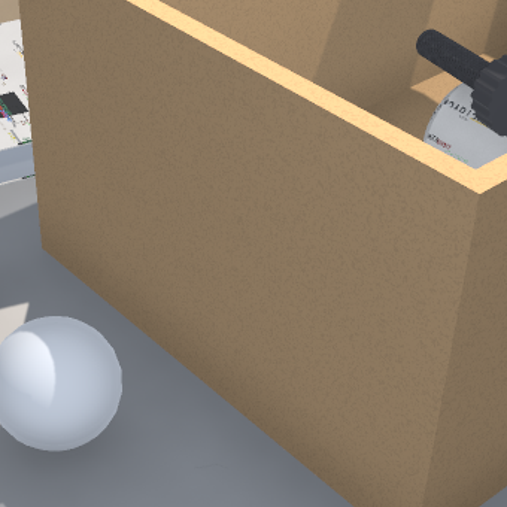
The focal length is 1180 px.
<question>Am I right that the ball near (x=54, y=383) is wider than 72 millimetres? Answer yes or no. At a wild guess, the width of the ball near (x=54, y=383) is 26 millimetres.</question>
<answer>No</answer>
